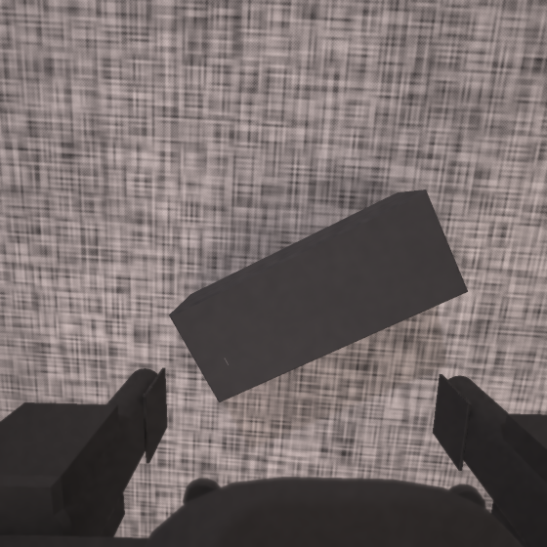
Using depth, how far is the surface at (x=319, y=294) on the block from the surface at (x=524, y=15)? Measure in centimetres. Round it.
15

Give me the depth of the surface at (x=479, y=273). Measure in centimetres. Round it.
17

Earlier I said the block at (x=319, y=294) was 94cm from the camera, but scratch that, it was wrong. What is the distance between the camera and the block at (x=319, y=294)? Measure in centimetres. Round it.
14

